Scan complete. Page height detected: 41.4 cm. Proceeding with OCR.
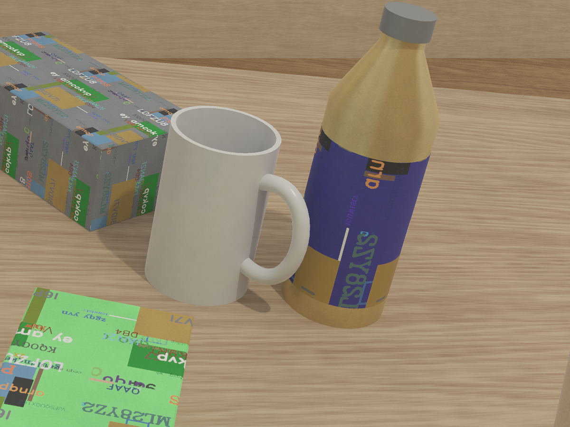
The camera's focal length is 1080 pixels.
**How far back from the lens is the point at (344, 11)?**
approx. 355.5 cm

